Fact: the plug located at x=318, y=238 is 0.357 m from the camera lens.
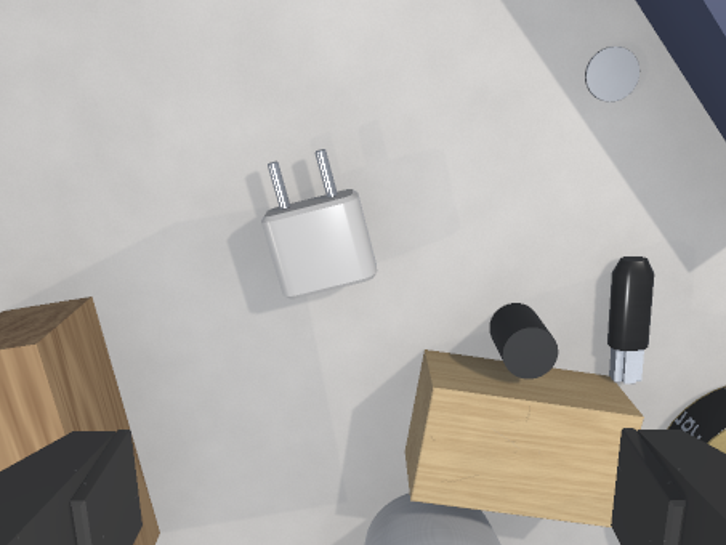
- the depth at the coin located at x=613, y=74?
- approximately 0.362 m
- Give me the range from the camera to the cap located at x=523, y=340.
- approximately 0.361 m
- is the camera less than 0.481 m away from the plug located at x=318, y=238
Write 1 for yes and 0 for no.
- 1
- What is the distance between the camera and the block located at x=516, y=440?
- approximately 0.363 m
